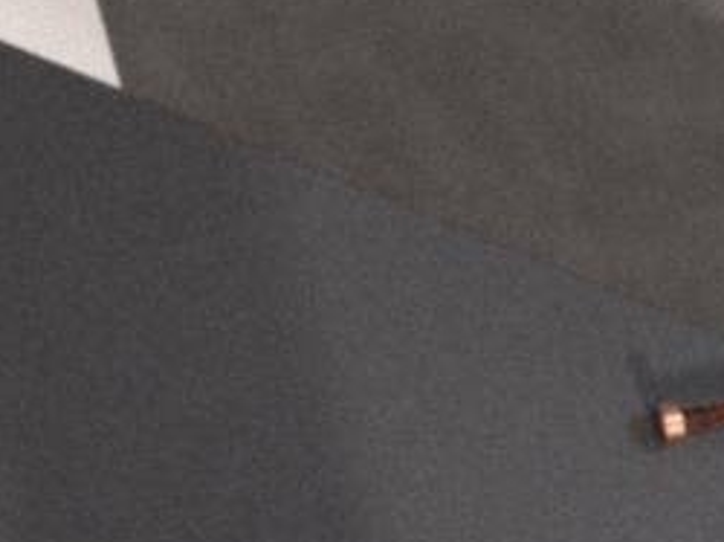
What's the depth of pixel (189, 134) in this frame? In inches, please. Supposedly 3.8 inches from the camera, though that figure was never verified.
13.4
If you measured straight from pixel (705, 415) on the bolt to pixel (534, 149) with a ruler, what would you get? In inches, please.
21
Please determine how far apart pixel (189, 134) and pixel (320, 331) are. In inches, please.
3
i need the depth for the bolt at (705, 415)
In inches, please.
10.8
